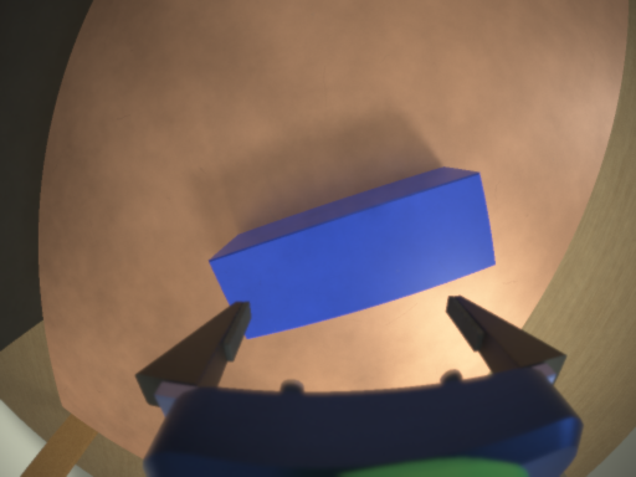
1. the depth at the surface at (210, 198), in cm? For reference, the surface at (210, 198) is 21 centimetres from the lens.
21 centimetres
